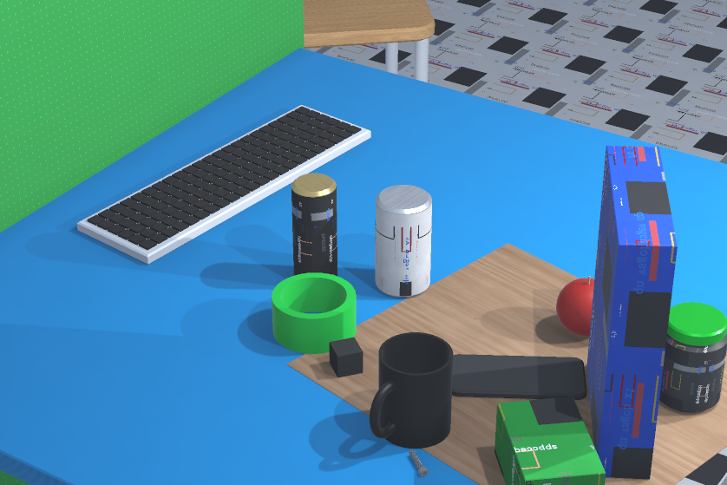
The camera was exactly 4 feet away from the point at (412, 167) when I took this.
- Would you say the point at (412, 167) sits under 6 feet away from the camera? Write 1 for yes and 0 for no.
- 1
